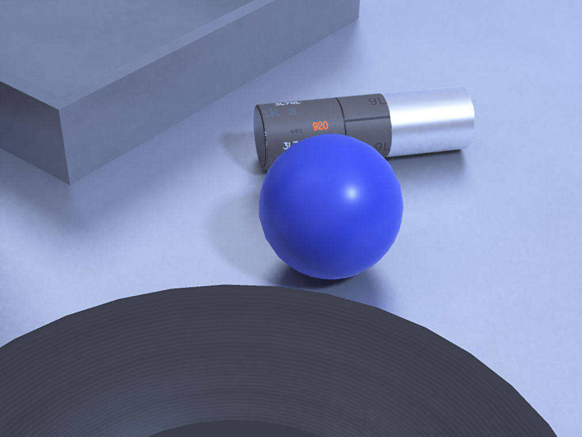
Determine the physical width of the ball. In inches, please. 1.5
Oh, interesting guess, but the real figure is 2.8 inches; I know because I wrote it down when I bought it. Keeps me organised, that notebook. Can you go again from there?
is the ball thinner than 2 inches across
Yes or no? No
